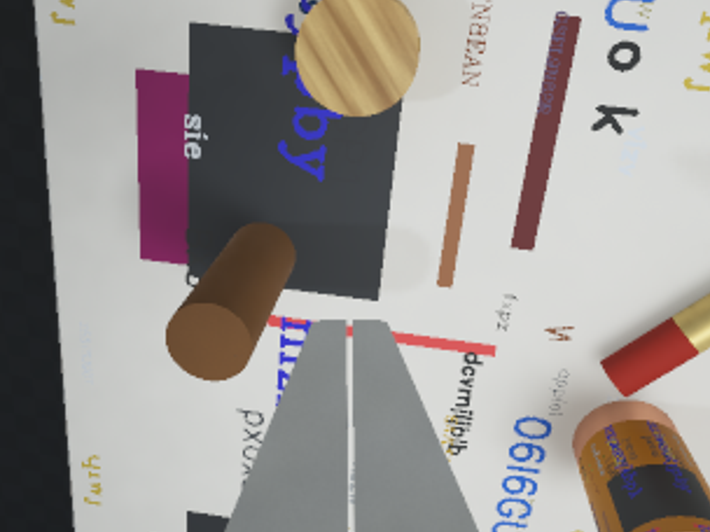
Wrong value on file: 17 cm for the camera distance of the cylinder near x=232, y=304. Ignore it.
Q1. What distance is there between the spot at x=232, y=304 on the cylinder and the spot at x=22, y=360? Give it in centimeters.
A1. Around 122.9 cm

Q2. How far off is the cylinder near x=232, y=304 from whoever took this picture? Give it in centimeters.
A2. Around 22.7 cm

